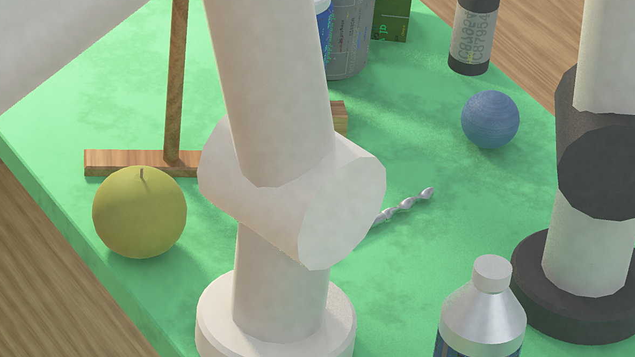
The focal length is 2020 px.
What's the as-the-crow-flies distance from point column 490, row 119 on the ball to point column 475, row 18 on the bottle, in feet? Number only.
0.5

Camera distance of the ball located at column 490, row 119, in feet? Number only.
6.3

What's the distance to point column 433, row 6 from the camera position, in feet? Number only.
11.5

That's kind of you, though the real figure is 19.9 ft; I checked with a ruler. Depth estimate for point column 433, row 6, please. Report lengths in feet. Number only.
19.9

